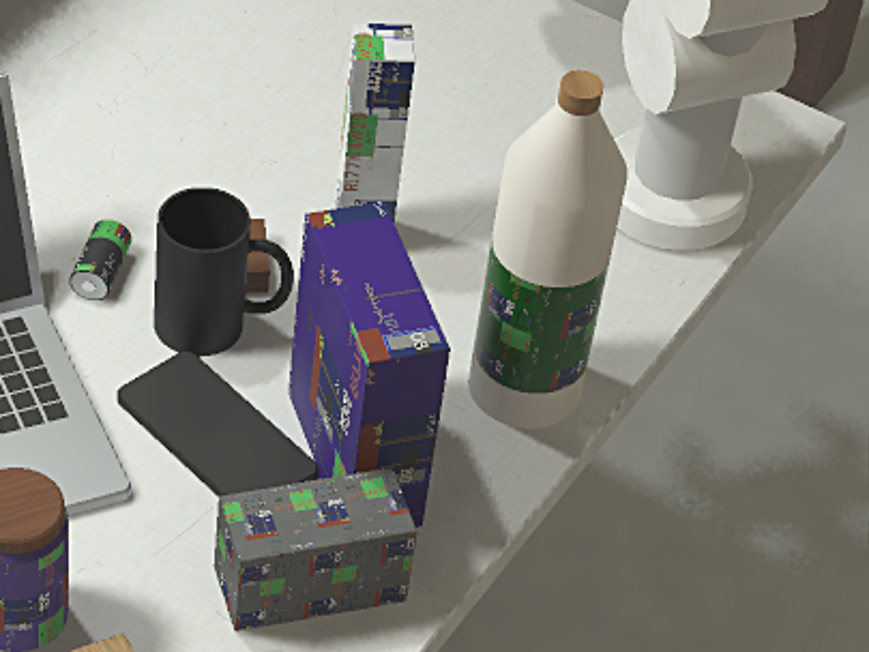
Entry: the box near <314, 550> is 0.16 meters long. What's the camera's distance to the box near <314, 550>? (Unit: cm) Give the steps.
Real span = 16.0 cm, as given
Opposite edges: (214, 566), (415, 532)
Span in the image = sqrt((415 - 214)**2 + (566 - 532)**2) = 204 px
Focal length ~ 2710 px
Distance = focal length * real span / span in the image = 2710 * 16.0 / 204 = 212.5 cm
